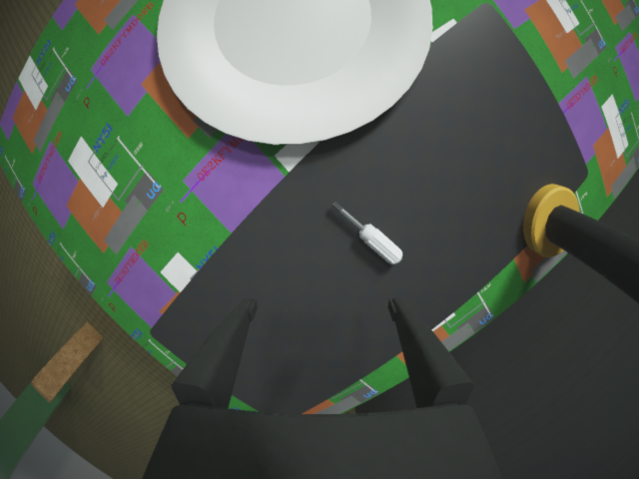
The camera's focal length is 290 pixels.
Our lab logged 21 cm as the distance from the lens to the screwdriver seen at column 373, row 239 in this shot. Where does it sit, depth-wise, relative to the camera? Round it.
21 cm
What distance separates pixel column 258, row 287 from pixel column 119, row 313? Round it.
approx. 17 cm
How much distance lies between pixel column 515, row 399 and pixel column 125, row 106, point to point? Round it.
approx. 61 cm
